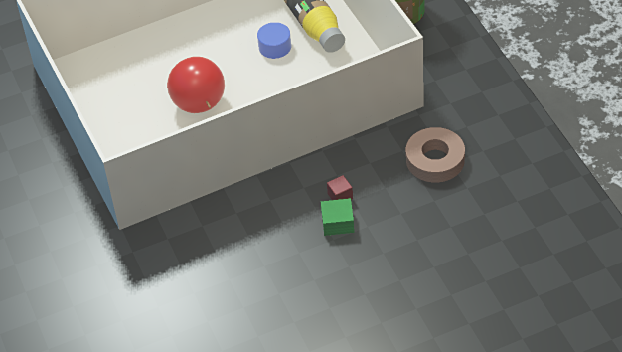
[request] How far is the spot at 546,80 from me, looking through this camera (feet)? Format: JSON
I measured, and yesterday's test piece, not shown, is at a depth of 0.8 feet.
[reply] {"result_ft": 10.2}
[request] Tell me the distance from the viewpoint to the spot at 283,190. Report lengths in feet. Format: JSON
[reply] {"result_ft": 6.3}
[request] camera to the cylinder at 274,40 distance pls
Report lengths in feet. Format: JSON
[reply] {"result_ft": 6.7}
